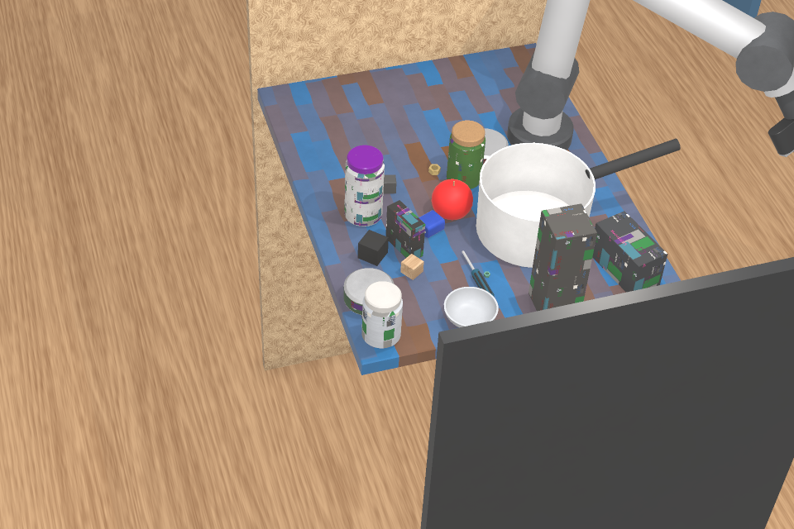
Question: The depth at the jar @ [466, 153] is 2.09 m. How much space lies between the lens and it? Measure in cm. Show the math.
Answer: Depth ≈ 209.0 cm, as given
No estimate is needed, so the answer is 209.0 cm.
